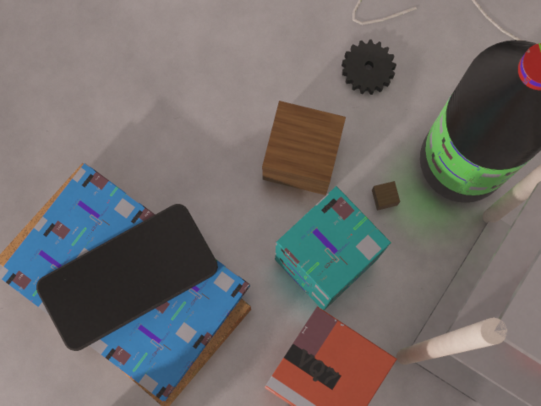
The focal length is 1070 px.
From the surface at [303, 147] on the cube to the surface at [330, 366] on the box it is 0.259m.
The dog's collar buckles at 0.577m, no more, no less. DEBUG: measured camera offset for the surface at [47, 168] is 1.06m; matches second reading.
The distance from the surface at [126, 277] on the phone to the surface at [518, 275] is 0.35m.
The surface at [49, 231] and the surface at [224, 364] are 0.209m apart.
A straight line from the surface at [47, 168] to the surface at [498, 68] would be 0.473m long.
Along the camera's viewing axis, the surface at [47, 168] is 1.06m out.
